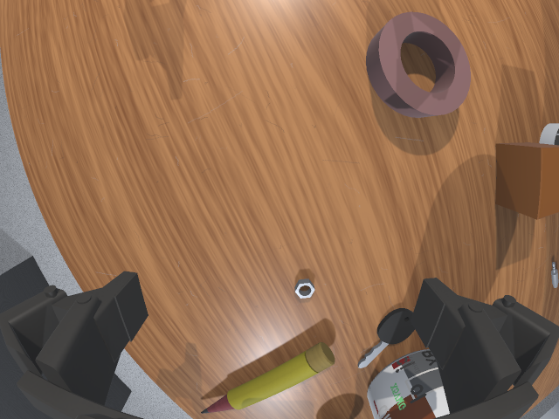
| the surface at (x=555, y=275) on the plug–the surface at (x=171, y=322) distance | 327 millimeters |
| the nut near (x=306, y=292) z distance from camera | 145 millimeters |
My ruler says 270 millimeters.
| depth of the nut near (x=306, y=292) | 270 millimeters |
